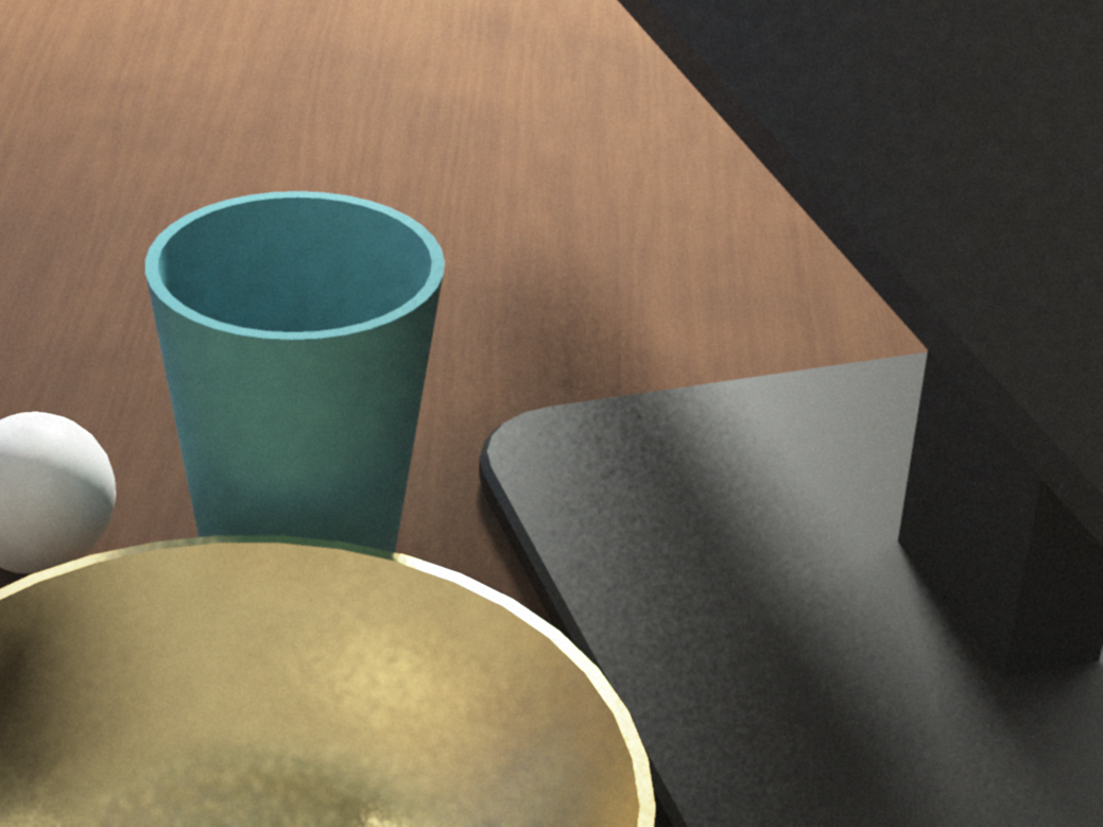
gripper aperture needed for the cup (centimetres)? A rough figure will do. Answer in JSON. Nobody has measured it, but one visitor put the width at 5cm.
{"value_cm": 6}
